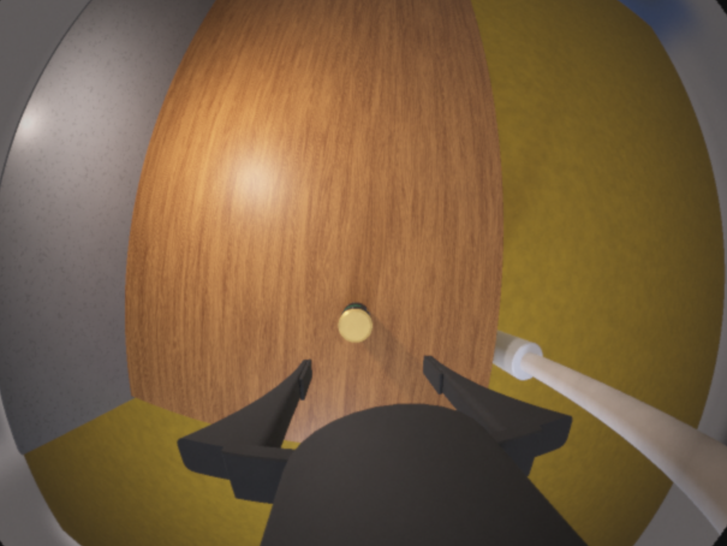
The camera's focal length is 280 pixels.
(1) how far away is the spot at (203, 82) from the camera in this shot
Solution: Looks like 562 mm.
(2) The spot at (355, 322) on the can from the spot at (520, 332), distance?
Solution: Roughly 1118 mm in a straight line.
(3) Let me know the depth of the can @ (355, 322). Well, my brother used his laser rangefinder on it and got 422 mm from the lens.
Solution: Depth: 422 mm.
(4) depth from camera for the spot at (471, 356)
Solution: 559 mm from the camera.
